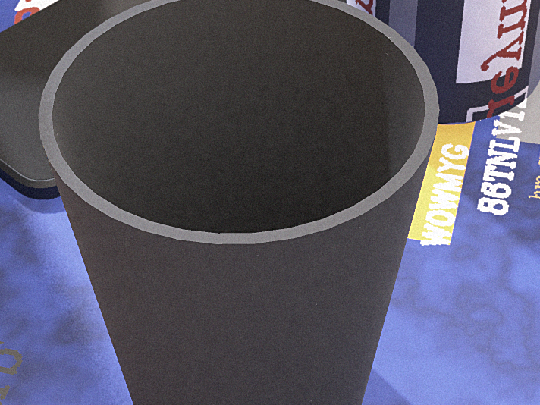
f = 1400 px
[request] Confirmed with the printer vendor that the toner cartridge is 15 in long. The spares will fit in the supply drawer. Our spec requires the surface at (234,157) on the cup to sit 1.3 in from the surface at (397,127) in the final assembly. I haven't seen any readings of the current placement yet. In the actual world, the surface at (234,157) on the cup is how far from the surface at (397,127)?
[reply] 2.2 in
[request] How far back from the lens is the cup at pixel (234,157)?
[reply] 14.5 in
